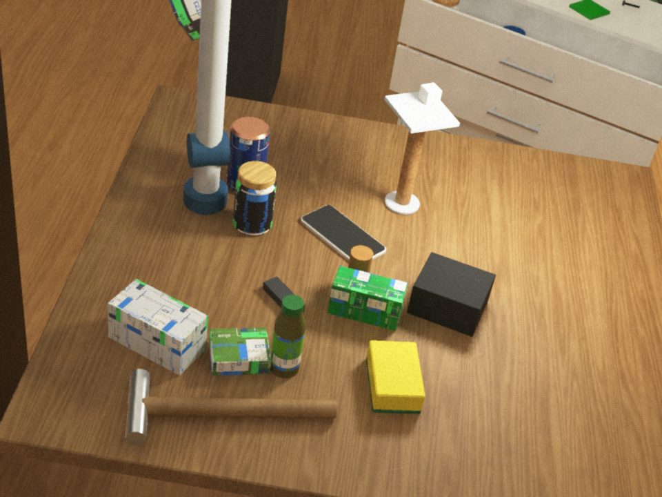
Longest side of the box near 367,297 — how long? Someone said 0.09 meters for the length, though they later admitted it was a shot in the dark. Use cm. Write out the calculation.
Depth ≈ 157.7 cm
Edges: (332, 289), (402, 307)
Span in pixels = √((402 − 332)² + (307 − 289)²) = 72 px
Focal length ≈ 1060 px
Actual span = depth × span in pixels ÷ focal length = 157.7 × 72 ÷ 1060 = 10.7 cm
